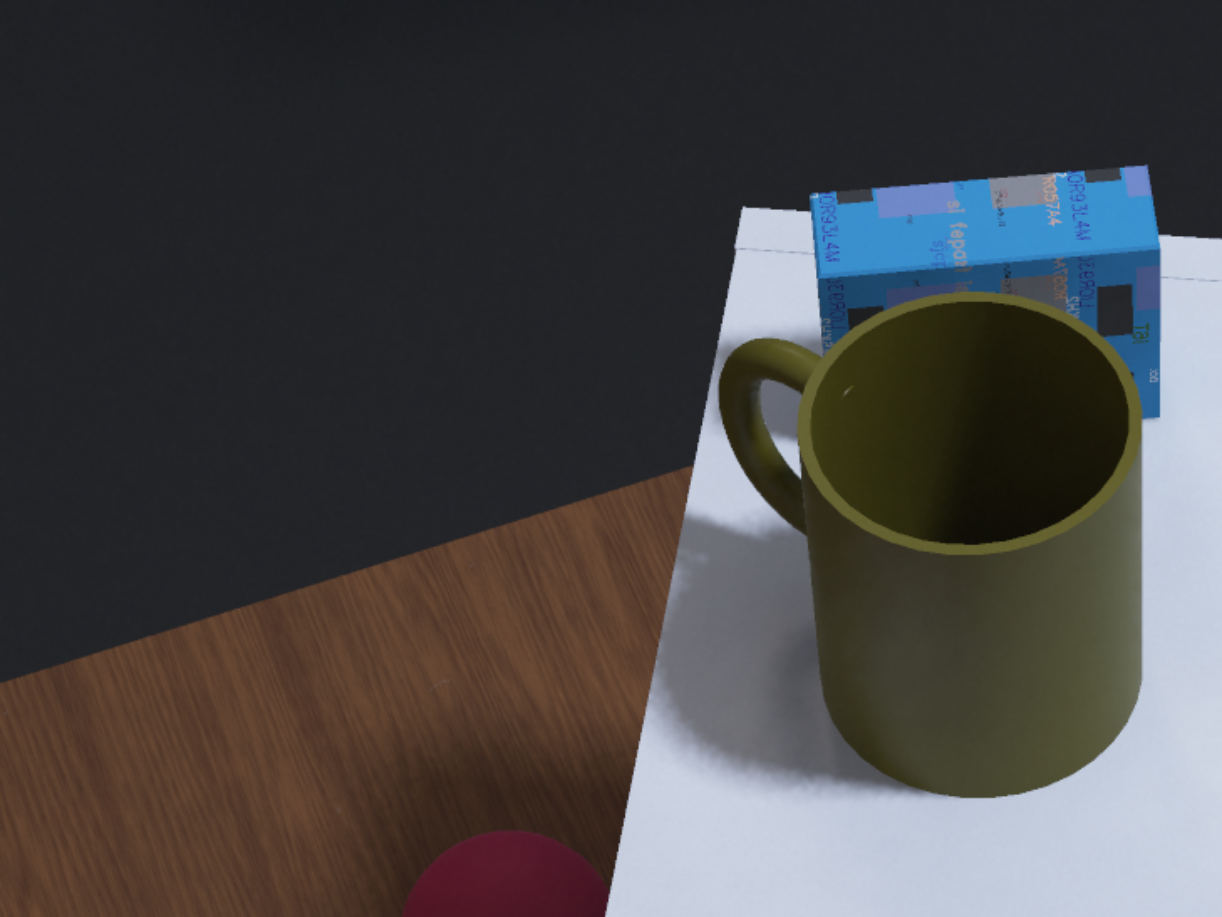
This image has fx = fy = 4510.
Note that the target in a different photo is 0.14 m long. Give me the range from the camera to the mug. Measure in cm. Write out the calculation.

Physical size: about 12.0 cm
Endpoints: (905, 303), (1024, 792)
Size in pixels = sqrt((1024 - 905)^2 + (792 - 303)^2) = 503 px
Distance from the camera = focal length * physical size / size in pixels = 4510 * 12.0 / 503 = 107.6 cm
